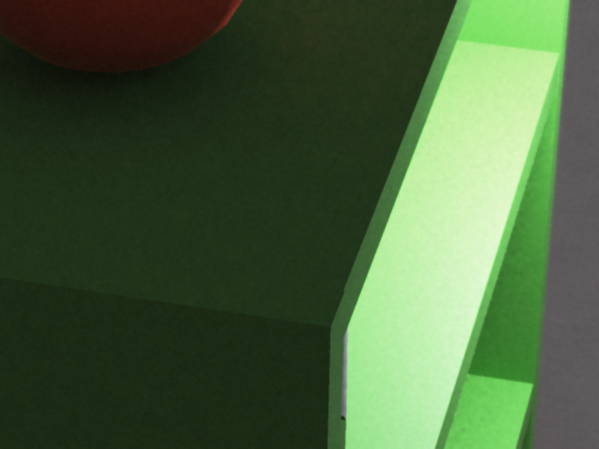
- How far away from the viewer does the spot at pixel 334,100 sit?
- Close to 67.6 centimetres.
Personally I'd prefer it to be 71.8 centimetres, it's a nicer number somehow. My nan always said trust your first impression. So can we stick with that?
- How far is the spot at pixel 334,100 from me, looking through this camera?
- Estimated at 67.6 centimetres.
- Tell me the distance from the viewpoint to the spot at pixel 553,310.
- Somewhere near 285.2 centimetres.
